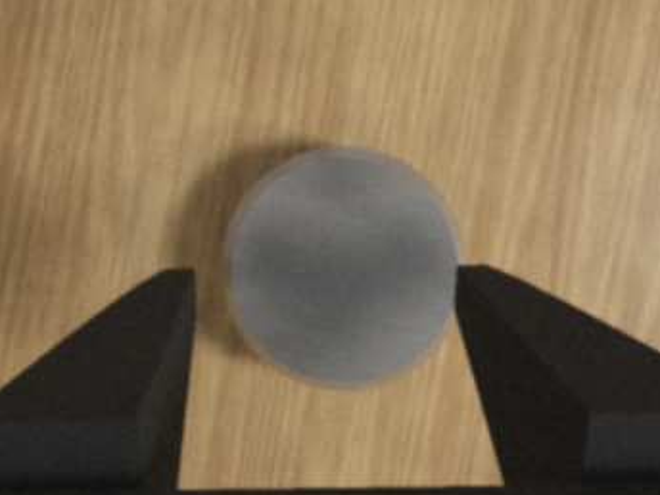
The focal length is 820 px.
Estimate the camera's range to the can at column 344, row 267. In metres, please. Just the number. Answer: 0.281
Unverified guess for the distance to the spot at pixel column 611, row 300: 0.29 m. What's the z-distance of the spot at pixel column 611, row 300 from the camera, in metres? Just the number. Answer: 0.317
